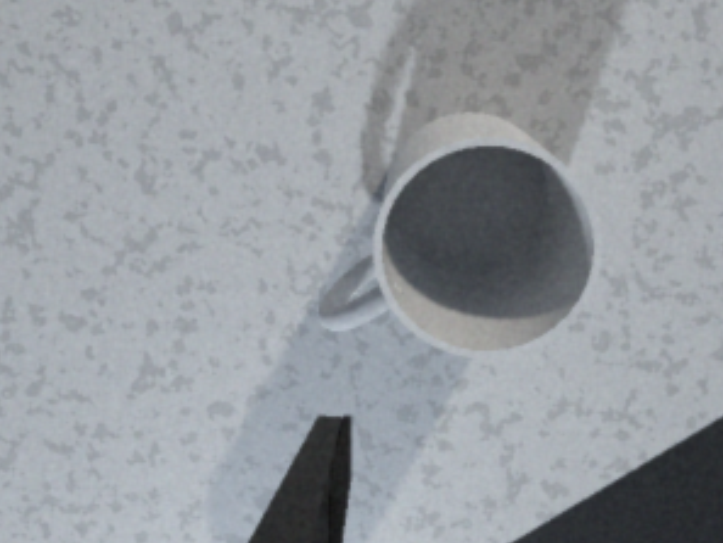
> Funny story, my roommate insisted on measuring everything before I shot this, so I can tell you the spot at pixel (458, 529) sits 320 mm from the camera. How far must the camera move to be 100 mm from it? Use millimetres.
220
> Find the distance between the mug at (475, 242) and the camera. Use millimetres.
282
